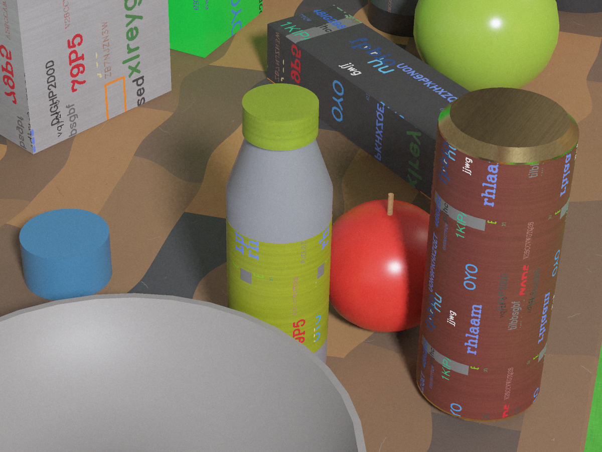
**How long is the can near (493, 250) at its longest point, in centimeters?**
Around 13.9 cm long.

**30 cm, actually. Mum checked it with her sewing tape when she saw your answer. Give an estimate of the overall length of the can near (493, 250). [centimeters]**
From what you told me, 30 cm.

